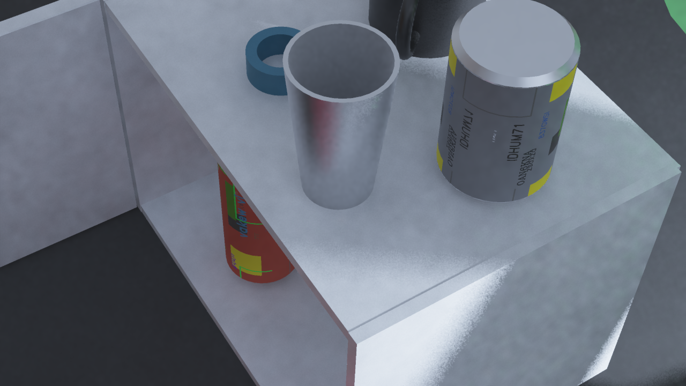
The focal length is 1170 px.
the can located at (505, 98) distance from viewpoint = 65.8 cm.
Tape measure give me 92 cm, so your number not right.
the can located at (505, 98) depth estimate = 92 cm.
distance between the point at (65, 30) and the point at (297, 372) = 44.1 cm.
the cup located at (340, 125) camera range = 91.7 cm.
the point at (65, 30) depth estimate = 118.6 cm.
